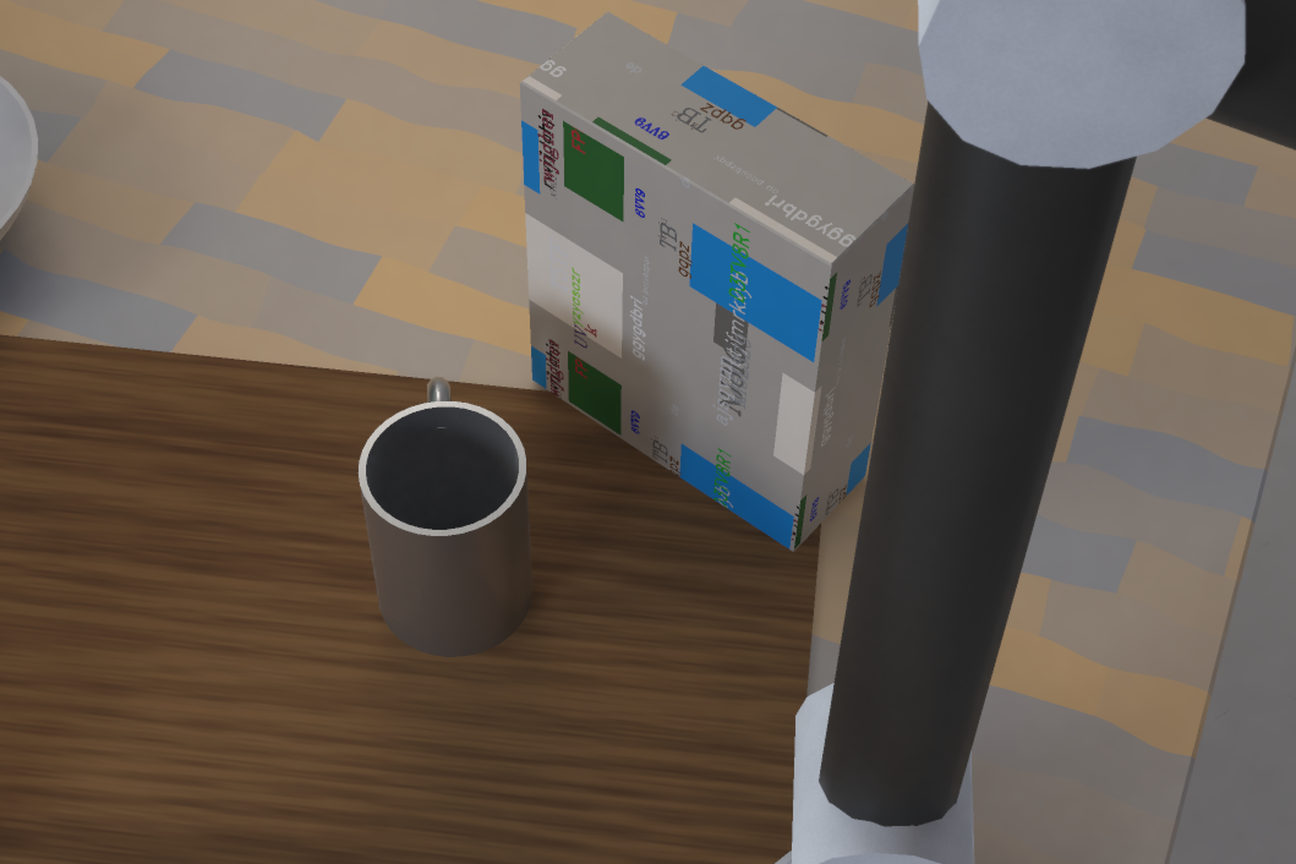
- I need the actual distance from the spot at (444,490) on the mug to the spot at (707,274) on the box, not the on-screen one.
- approx 161 millimetres
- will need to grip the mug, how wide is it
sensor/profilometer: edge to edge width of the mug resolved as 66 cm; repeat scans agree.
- About 66 millimetres, going by the photo. Is 66 cm a typo?
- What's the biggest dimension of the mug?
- 118 millimetres end to end.
